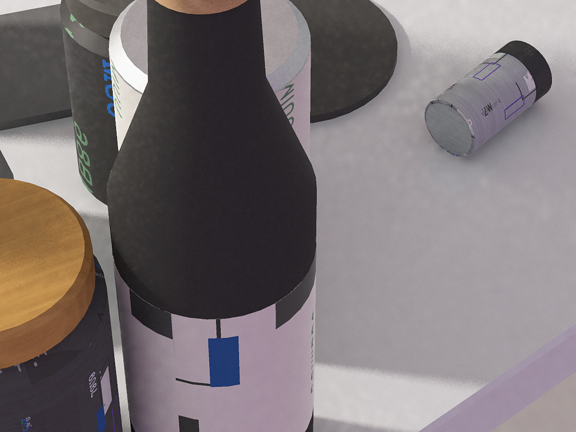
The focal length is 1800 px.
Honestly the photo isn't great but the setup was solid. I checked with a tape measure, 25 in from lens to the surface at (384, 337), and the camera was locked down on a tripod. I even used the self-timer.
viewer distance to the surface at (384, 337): 25 in
